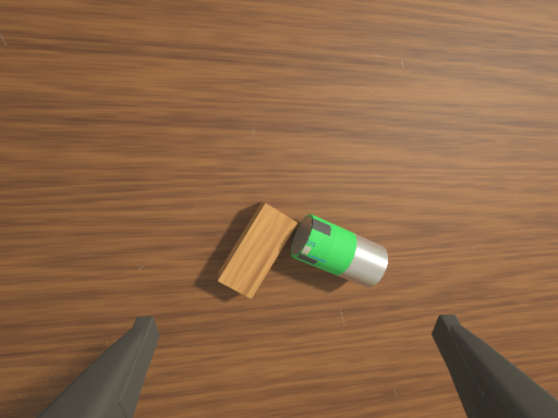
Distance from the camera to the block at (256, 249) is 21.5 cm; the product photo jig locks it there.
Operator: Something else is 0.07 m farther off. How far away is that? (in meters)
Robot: Going by the figure you gave, it's 0.285 m.
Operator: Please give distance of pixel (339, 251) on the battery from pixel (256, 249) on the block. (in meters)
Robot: Straight line: 0.056 m.
